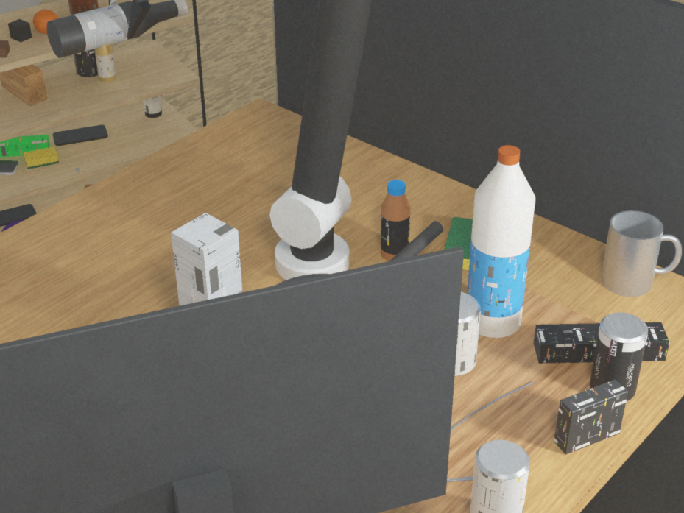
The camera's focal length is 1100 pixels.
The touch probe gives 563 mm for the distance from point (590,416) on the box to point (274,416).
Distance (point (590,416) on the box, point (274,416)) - 563 mm
